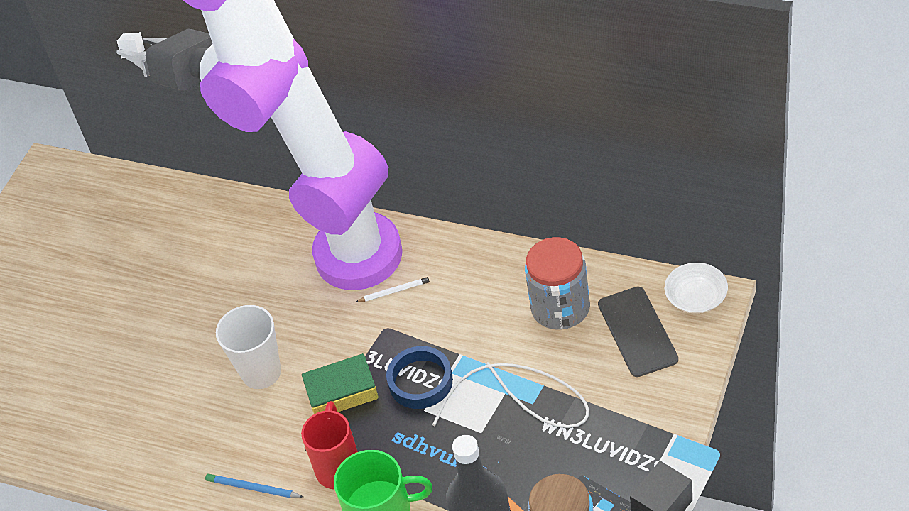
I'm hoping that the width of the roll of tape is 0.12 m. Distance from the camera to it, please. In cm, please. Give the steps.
Real size ≈ 9.3 cm
Endpoints: (388, 386), (450, 368)
Apparent size = √((450 − 388)² + (386 − 368)²) = 65 px
Focal length ≈ 1660 px
Distance from the camera = focal length × real size ÷ apparent size = 1660 × 9.3 ÷ 65 = 237.5 cm
